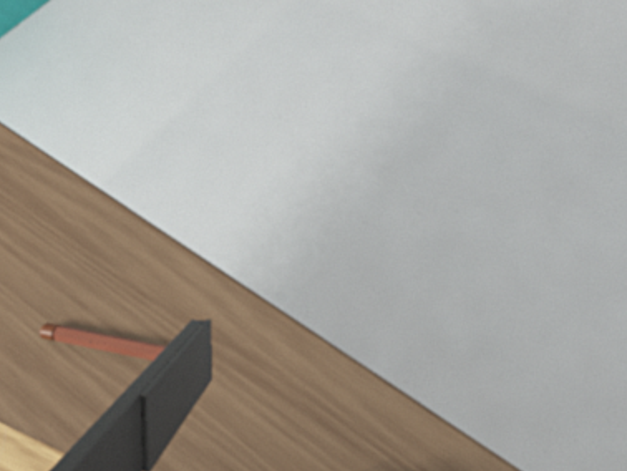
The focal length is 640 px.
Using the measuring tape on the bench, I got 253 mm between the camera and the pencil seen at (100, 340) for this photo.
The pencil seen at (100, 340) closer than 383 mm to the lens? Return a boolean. True
